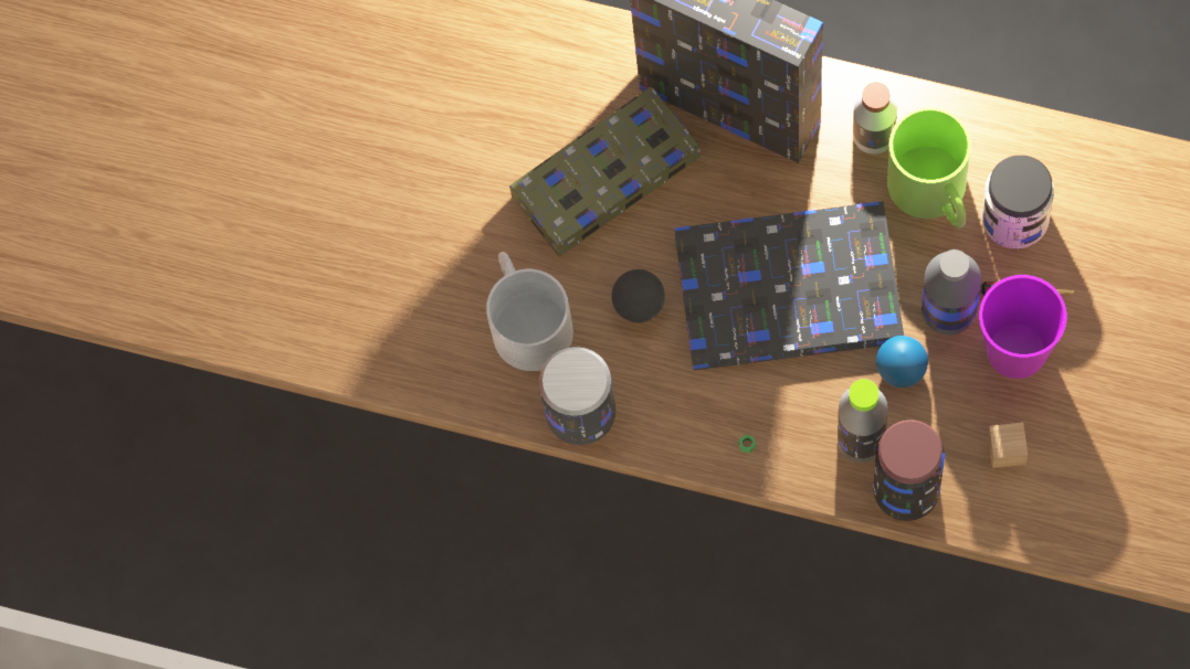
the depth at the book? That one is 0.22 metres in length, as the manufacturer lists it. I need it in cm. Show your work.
True span = 22.0 cm (as stated)
Endpoints: (684, 299), (893, 272)
Apparent span = sqrt((893 - 684)^2 + (299 - 272)^2) = 211 px
Focal length ≈ 3620 px
Depth = focal length * true span / apparent span = 3620 * 22.0 / 211 = 377.4 cm
